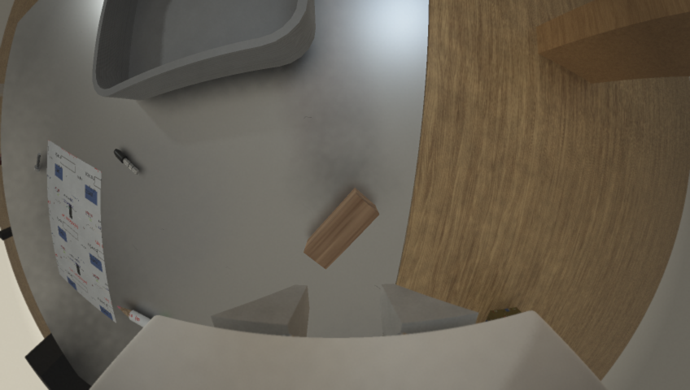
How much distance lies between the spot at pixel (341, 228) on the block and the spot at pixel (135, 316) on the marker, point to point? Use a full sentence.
The segment joining the spot at pixel (341, 228) on the block and the spot at pixel (135, 316) on the marker has a length of 0.366 metres.
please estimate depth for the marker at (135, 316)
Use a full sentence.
The range from the camera to the marker at (135, 316) is 0.266 metres.
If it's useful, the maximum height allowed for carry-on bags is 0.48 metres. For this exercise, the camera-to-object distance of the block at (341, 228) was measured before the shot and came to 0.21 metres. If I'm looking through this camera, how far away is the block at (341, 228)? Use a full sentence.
The camera depth at the block at (341, 228) is 0.21 metres.
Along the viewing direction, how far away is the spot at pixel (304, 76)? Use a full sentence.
The camera is separated from the spot at pixel (304, 76) by 0.209 metres.
